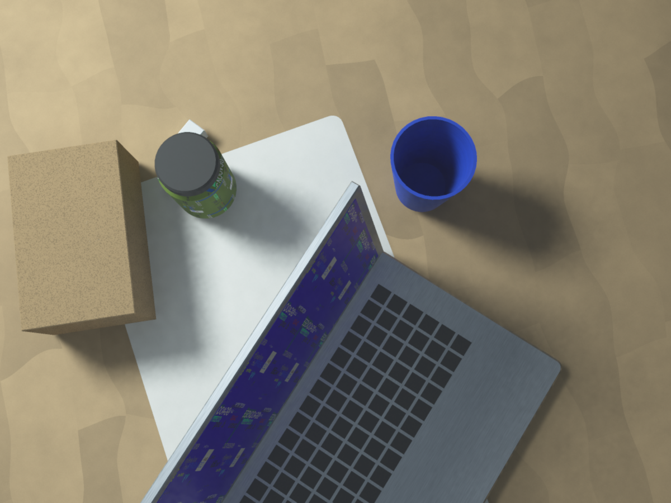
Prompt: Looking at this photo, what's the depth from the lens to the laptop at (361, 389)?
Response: 28.4 inches

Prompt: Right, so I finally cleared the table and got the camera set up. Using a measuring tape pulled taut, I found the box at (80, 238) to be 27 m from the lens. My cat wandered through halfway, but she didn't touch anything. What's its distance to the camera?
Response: 27 m can't be right. It looks like about 26.9 inches.

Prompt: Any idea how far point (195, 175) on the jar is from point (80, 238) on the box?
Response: 5.1 inches

